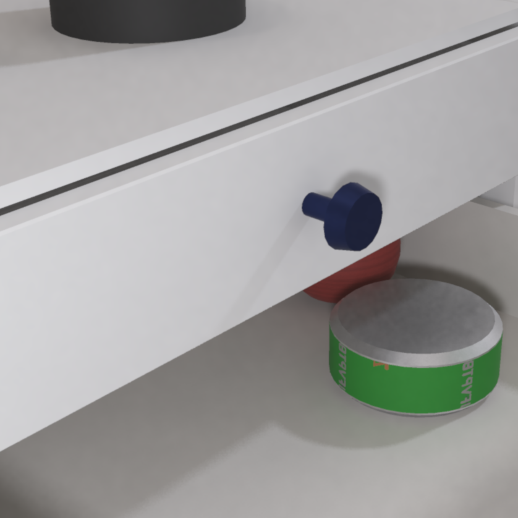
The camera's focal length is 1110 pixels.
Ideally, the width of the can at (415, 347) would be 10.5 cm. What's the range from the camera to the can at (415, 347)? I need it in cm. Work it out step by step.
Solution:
Physical size ≈ 8.2 cm
Opposite edges: (329, 348), (501, 348)
Size in the image = 501 - 329 = 172 px
Depth = focal length × physical size / size in the image = 1110 × 8.2 / 172 = 52.9 cm
